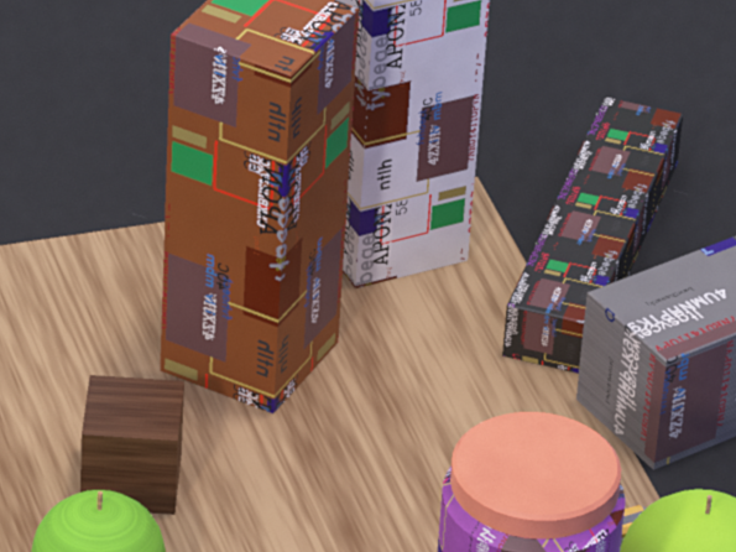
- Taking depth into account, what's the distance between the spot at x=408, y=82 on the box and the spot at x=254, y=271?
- approximately 0.15 m
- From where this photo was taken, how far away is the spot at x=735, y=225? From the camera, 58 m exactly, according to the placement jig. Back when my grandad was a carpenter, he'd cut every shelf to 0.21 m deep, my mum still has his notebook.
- About 2.51 m, going by the photo. Is 58 m a typo?
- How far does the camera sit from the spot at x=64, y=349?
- approximately 2.38 m
